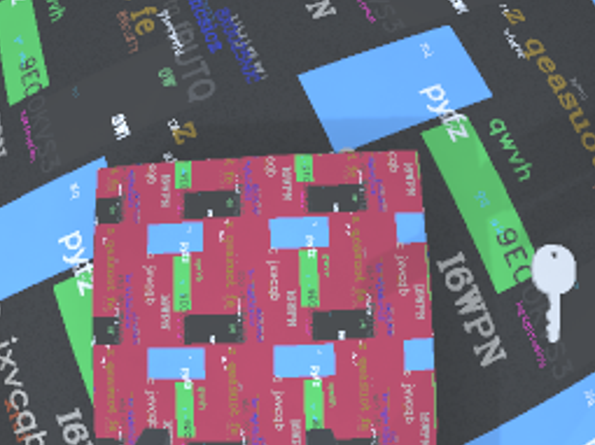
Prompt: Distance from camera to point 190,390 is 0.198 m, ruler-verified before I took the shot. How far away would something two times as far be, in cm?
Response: 39.6

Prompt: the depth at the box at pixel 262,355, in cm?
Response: 20.1

